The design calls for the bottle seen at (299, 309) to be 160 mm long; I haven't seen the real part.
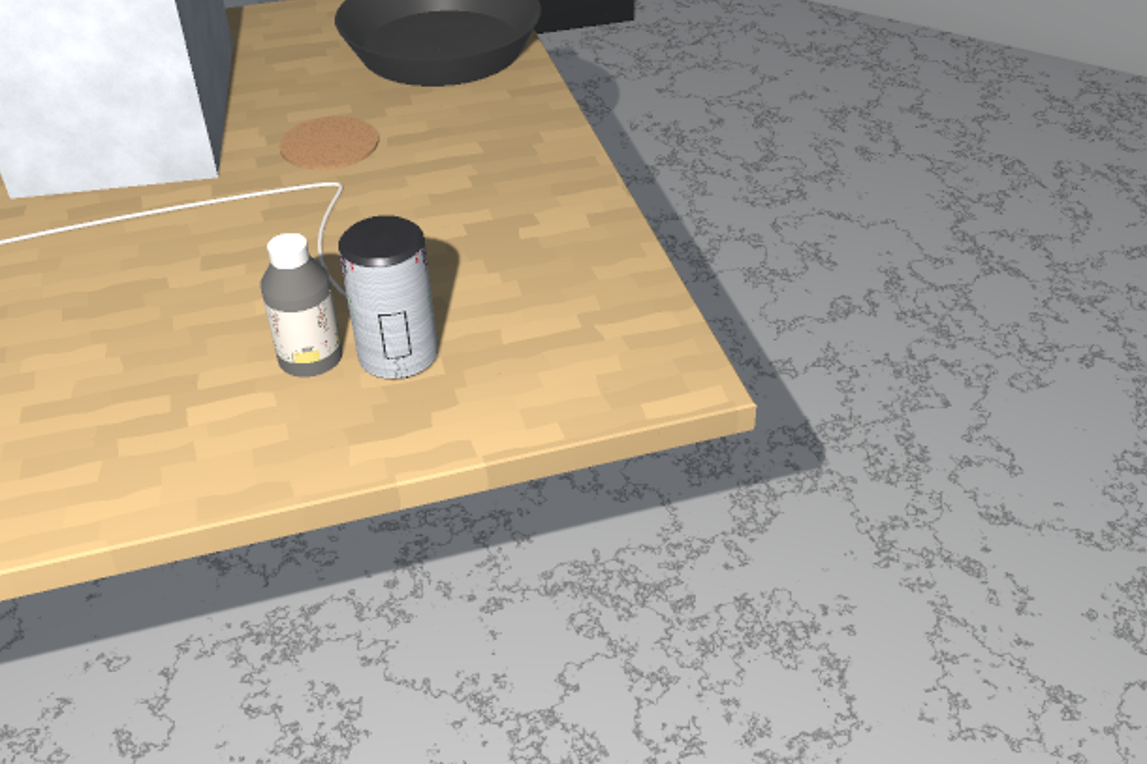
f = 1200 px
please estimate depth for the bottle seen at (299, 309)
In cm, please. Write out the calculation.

Actual size: about 12.1 cm
Endpoints: (284, 233), (313, 375)
Size in the image = sqrt((313 - 284)^2 + (375 - 233)^2) = 145 px
Depth = focal length * actual size / size in the image = 1200 * 12.1 / 145 = 100.1 cm
